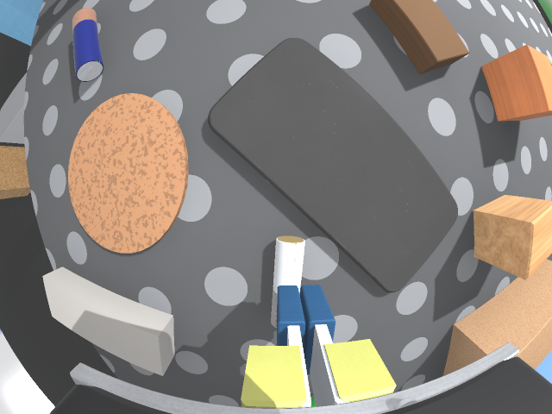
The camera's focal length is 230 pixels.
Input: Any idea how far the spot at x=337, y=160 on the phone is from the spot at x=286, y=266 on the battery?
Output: approximately 5.6 centimetres
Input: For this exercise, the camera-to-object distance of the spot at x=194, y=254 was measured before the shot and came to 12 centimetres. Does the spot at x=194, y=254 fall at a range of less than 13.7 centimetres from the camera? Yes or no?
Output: yes
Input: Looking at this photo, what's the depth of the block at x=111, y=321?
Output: approximately 10.2 centimetres
